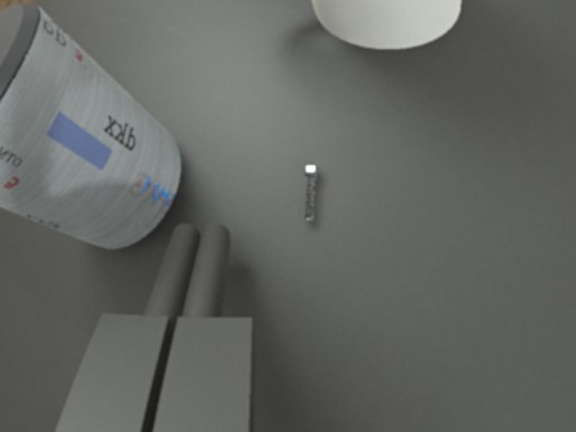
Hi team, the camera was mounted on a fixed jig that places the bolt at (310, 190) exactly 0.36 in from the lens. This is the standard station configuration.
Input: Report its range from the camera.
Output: 0.36 in can't be right. It looks like about 6.2 in.
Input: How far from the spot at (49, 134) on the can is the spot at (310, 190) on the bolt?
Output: ~4.1 in.
